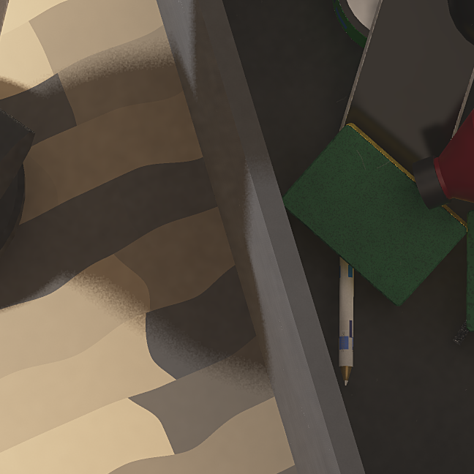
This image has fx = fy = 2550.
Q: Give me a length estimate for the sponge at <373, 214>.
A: ~0.1 metres.
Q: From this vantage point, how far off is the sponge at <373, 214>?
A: ~1.54 metres.
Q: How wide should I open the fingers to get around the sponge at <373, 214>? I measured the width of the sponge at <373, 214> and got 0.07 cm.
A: It looks closer to 0.07 metres, so I'd double-check that 0.07 cm.
